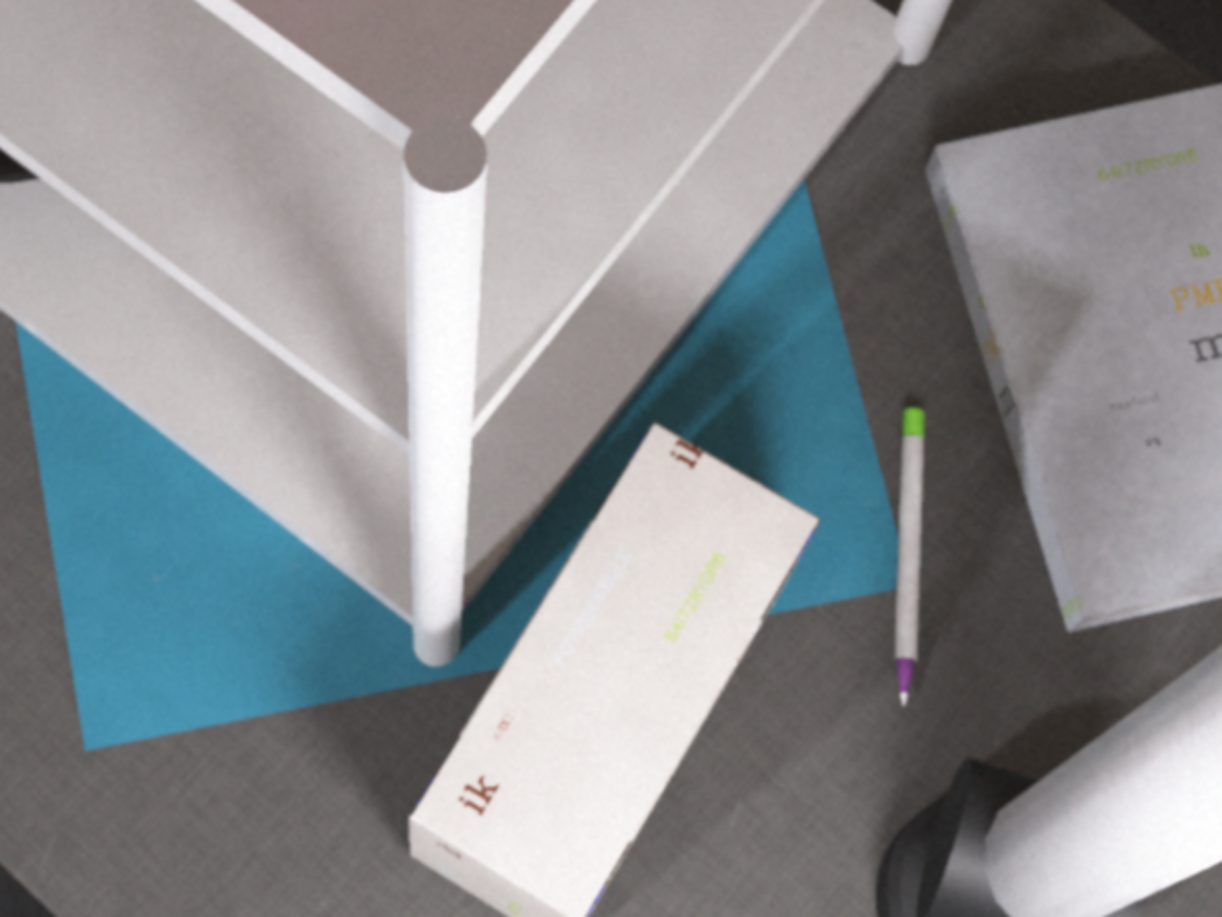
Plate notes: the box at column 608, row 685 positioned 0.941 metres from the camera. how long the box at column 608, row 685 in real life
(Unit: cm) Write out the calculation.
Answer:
Distance ~ 94.1 cm (given)
Edges: (481, 897), (733, 470)
Span in pixels = sqrt((733 - 481)**2 + (897 - 470)**2) = 496 px
Focal length ~ 2700 px
Real span = distance * span in pixels / focal length = 94.1 * 496 / 2700 = 17.3 cm
